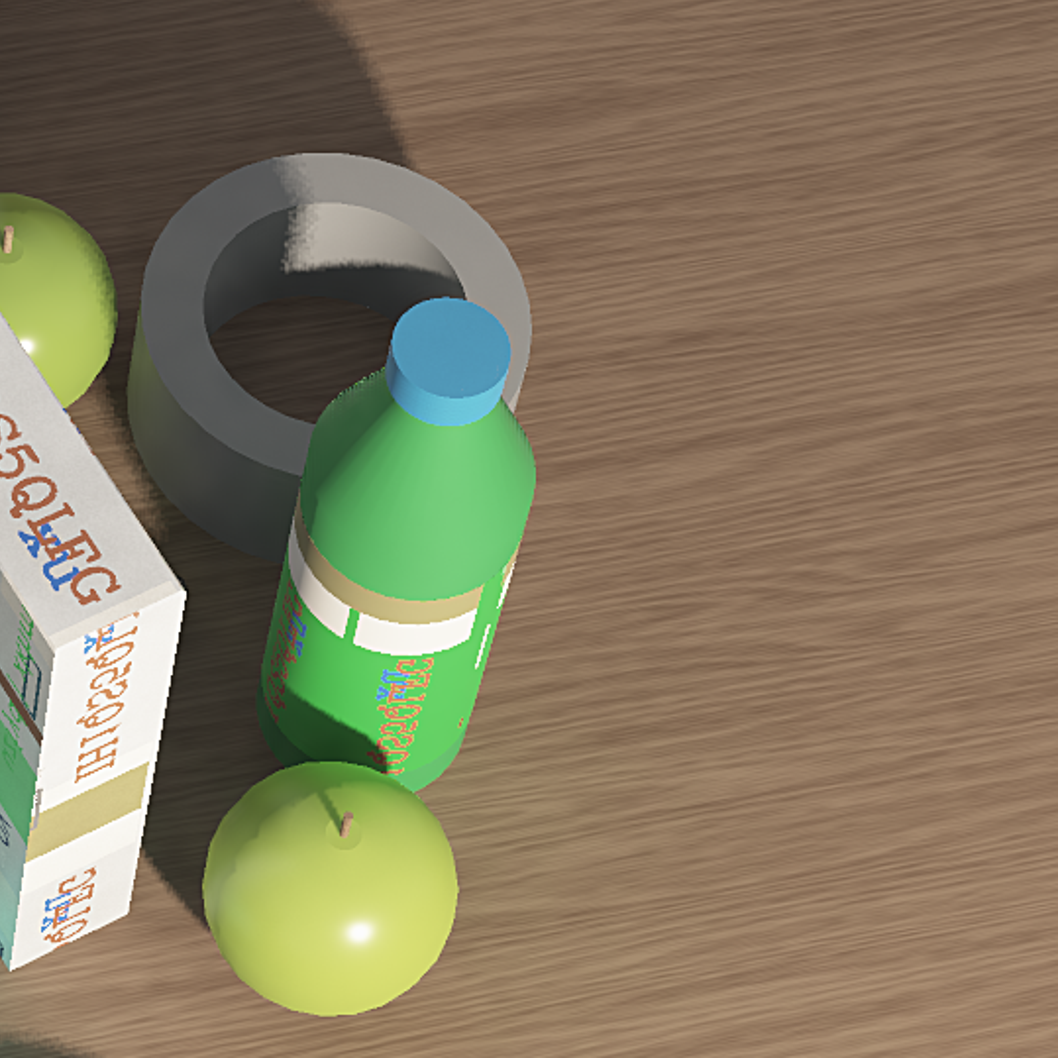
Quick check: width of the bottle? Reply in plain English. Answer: Probably around 0.06 m.
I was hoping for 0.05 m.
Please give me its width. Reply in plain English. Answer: I'd put it at 0.06 m.
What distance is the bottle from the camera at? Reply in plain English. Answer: I'd estimate 1.31 m.
